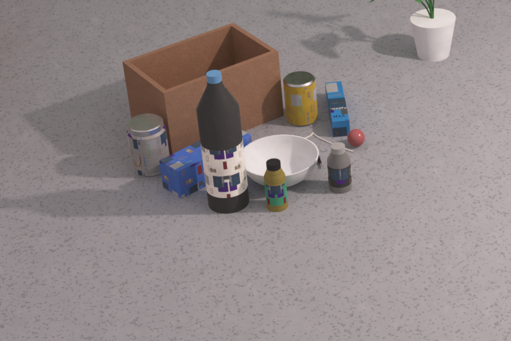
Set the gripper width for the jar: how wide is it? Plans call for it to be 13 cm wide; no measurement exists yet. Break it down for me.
Depth ≈ 287.8 cm
Opposite edges: (129, 148), (167, 142)
Apparent size = √((167 − 129)² + (148 − 142)²) = 38 px
Focal length ≈ 1310 px
True size = depth × apparent size / focal length = 287.8 × 38 / 1310 = 8.3 cm
